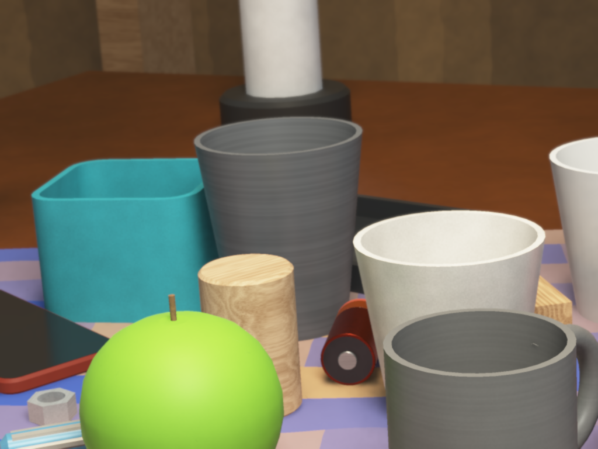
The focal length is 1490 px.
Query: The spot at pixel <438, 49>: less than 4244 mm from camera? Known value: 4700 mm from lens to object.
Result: no
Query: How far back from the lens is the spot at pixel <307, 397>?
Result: approx. 963 mm
